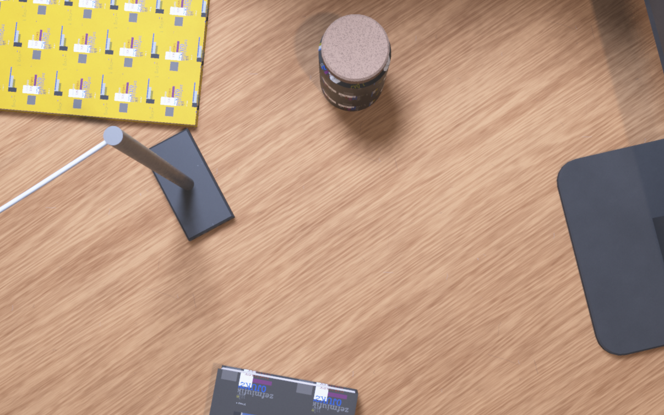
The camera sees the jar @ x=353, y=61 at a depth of 78.9 centimetres.
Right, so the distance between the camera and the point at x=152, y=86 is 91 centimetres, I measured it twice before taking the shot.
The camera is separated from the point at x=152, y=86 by 91 centimetres.
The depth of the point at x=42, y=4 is 91.8 centimetres.
